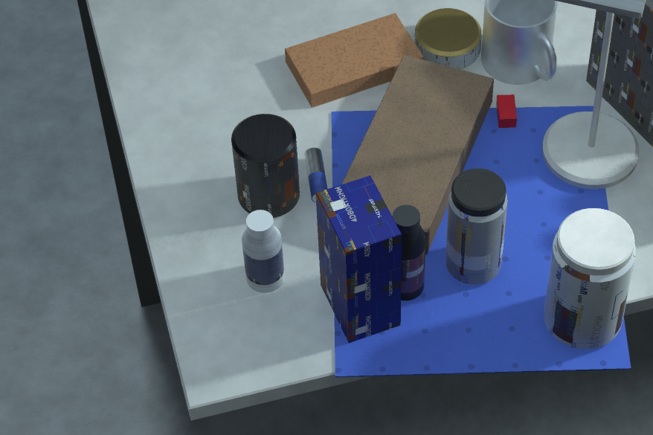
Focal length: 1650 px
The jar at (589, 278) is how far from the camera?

1.73 m

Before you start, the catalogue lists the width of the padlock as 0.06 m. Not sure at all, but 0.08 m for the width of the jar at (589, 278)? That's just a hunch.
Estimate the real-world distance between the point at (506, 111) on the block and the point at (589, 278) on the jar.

0.36 m

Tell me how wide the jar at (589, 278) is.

0.09 m

